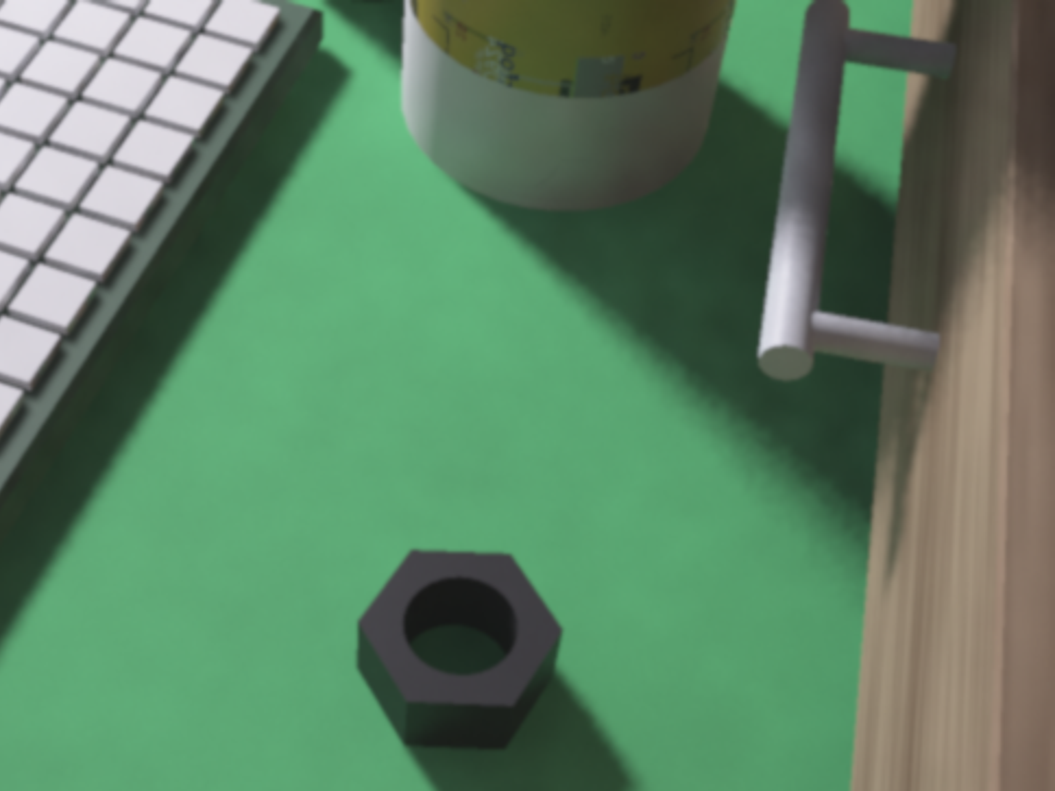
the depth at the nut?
I'd say 39.1cm.

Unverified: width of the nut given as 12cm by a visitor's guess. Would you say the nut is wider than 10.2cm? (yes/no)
no

